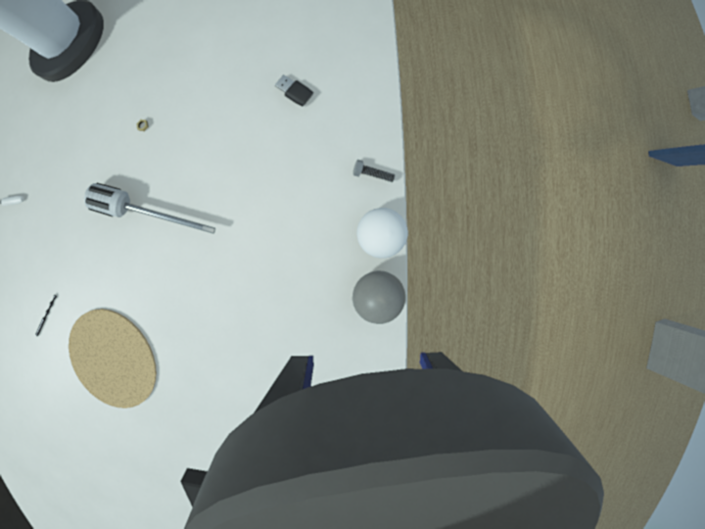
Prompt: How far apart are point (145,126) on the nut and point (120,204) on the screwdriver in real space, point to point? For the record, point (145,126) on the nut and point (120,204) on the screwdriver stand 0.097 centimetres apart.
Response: I think there's been a mix-up: it looks like 6.9 centimetres, not 0.097 centimetres.

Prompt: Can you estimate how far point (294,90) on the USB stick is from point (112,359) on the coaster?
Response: 28.8 centimetres.

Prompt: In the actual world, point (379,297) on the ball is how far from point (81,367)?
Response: 29.2 centimetres.

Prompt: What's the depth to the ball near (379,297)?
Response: 24.4 centimetres.

